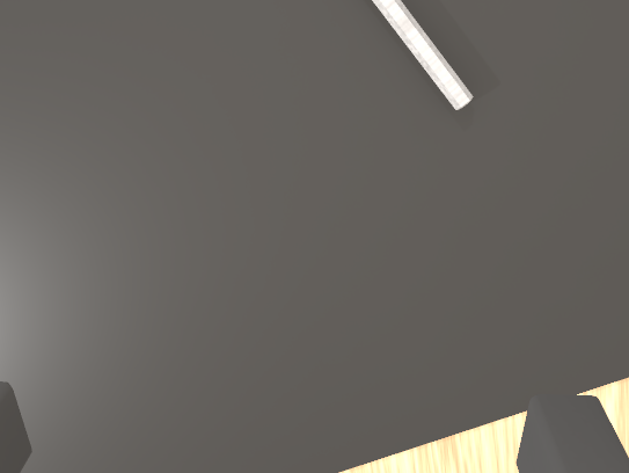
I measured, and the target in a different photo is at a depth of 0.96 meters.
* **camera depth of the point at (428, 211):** 0.171 meters.
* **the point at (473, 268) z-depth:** 0.174 meters.
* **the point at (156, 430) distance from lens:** 0.201 meters.
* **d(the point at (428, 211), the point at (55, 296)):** 0.118 meters.
